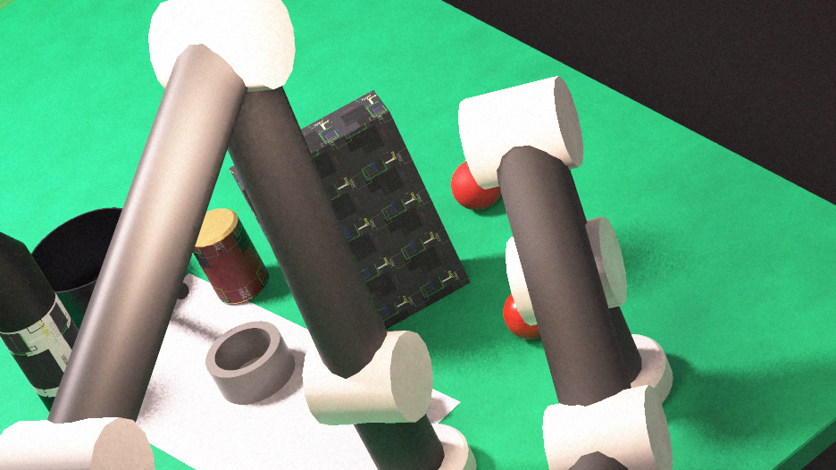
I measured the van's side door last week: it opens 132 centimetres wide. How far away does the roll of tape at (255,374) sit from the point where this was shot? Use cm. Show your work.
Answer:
Physical size ~ 9.8 cm
Opposite edges: (215, 382), (285, 343)
Size in the image = sqrt((285 - 215)**2 + (382 - 343)**2) = 80 px
Focal length ~ 2410 px
Distance = focal length * physical size / size in the image = 2410 * 9.8 / 80 = 295.2 cm
